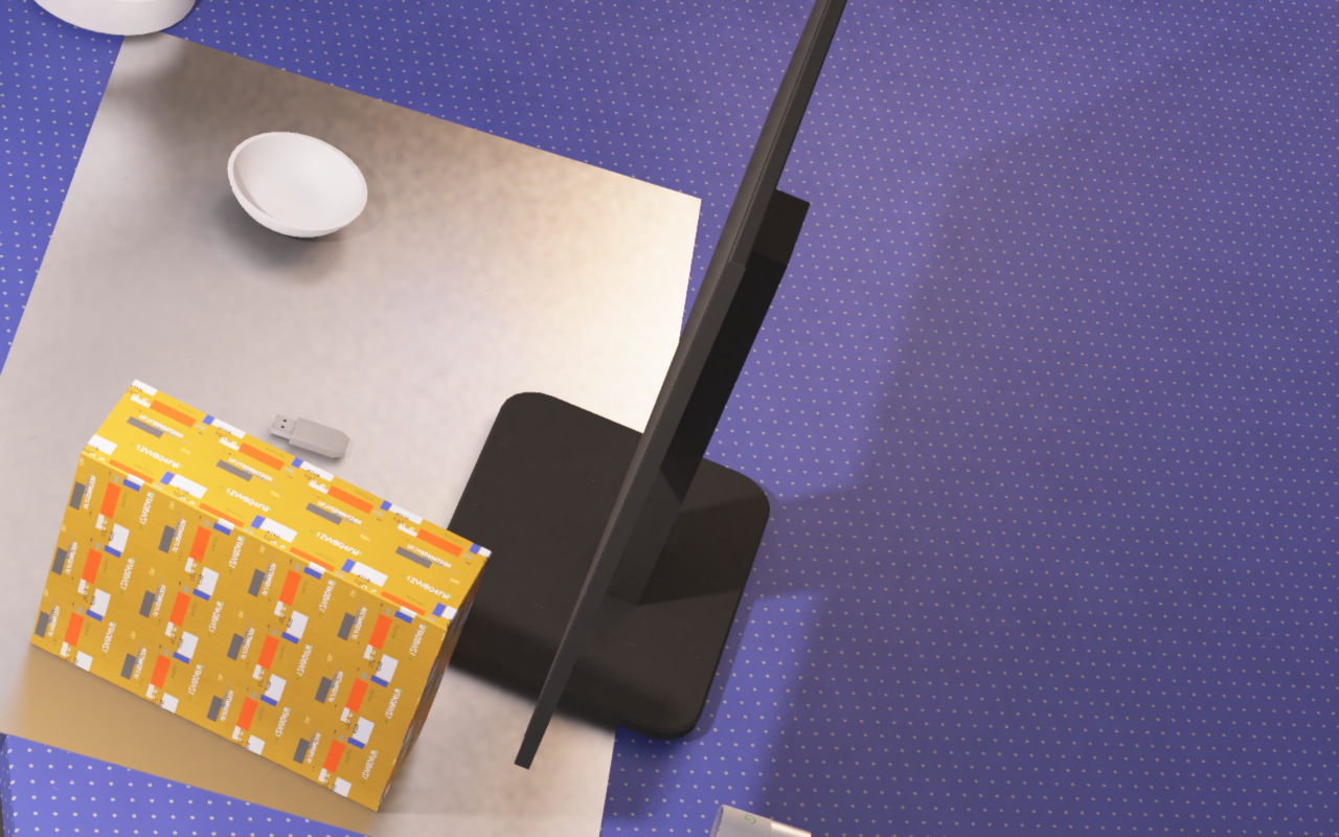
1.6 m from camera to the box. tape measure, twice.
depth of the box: 1.6 m
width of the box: 0.19 m
